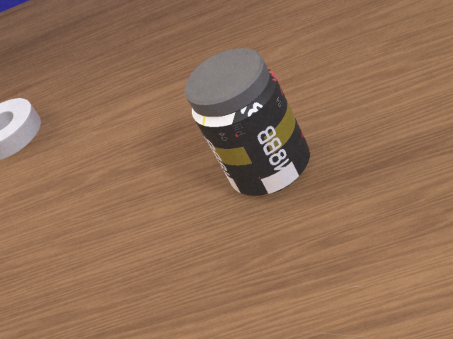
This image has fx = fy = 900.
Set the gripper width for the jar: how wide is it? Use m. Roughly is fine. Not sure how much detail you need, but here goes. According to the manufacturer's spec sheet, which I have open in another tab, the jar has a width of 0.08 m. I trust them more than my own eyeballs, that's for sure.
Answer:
0.08 m
